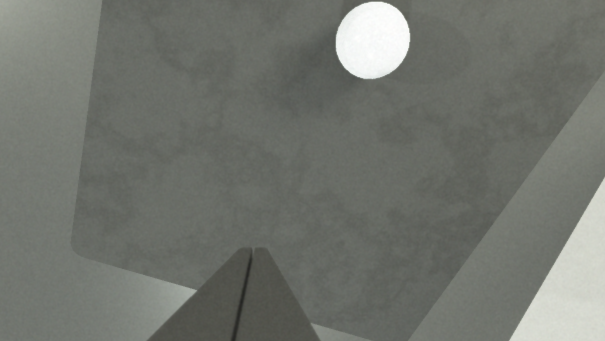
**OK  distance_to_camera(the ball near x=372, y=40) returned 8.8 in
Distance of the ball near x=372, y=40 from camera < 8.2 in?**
nope

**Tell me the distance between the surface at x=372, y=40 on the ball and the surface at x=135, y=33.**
Straight line: 7.1 in.

